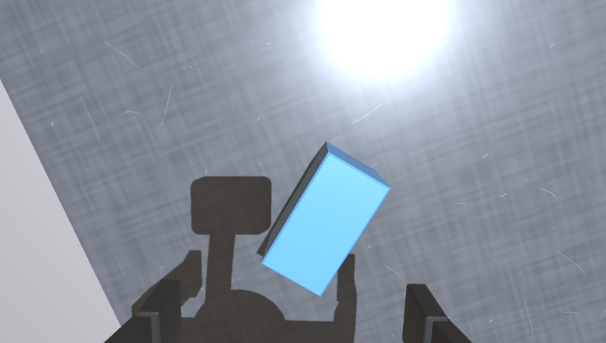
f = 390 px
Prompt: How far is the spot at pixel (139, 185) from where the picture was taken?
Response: Maybe 258 millimeters.

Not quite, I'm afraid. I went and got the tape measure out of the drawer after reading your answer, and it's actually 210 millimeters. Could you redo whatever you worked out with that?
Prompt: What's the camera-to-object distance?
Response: Depth: 210 millimeters.

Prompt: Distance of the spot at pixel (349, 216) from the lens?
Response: That's 164 millimeters.

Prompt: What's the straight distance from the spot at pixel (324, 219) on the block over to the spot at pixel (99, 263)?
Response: I get 139 millimeters.

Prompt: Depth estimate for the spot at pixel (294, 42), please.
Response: The depth is 194 millimeters.

